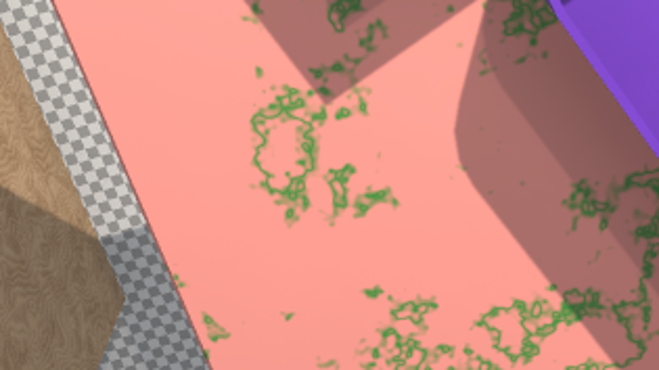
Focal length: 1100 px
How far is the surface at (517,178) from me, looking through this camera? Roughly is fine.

roughly 42 centimetres

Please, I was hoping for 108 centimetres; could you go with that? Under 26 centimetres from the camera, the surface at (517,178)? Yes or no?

no

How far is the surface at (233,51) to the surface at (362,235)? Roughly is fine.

roughly 9 centimetres

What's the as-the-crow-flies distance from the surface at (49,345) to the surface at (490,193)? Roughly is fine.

roughly 81 centimetres

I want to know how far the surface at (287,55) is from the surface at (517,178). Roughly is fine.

roughly 10 centimetres

